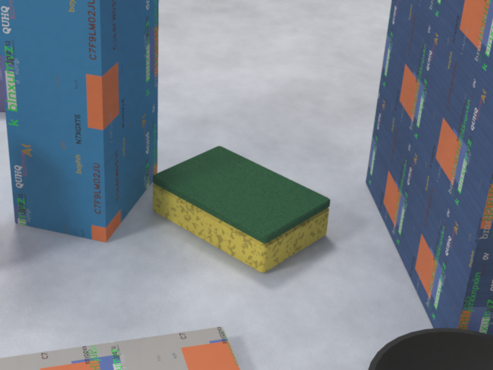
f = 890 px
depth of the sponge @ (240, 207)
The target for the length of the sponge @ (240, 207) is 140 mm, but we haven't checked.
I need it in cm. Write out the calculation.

Real size ≈ 11.2 cm
Edge pixels: (162, 171), (311, 243)
Size in the image = √((311 - 162)² + (243 - 171)²) = 165 px
Depth = focal length · real size / size in the image = 890 · 11.2 / 165 = 60.4 cm
